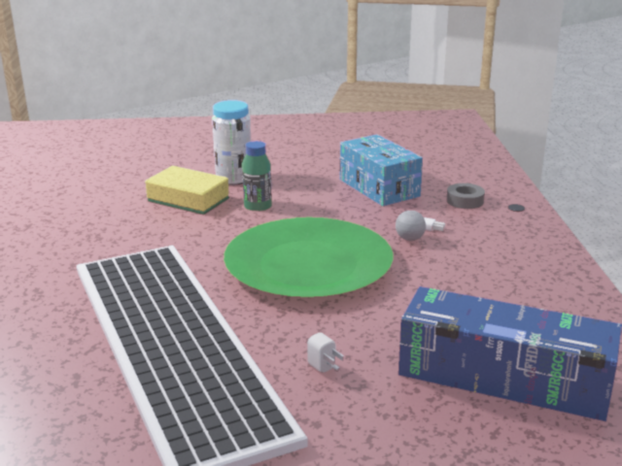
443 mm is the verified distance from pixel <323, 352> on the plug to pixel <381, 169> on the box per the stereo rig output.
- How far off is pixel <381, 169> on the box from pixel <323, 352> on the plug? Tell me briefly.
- Between pixel <323, 352> on the plug and pixel <381, 169> on the box, the distance is 443 mm.
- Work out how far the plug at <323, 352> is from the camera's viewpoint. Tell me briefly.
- The depth of the plug at <323, 352> is 871 mm.
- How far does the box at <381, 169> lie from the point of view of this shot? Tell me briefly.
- The box at <381, 169> sits 1243 mm from the camera.
